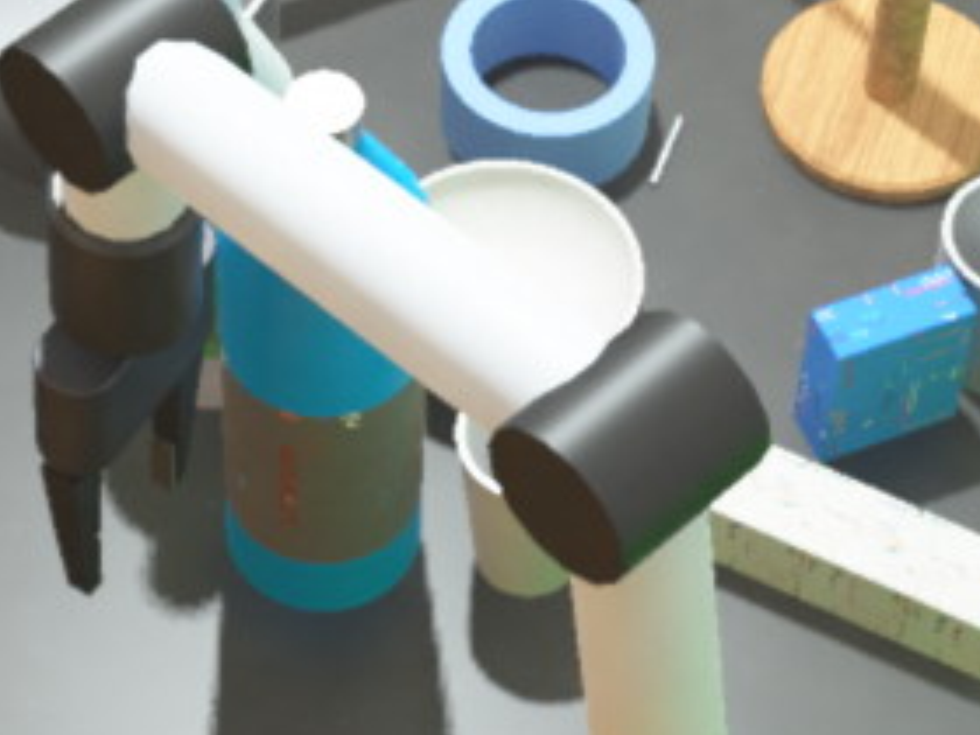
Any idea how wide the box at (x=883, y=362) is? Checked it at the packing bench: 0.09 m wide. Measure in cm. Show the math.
Real size = 9.0 cm, as given
No estimate is needed, so the answer is 9.0 cm.
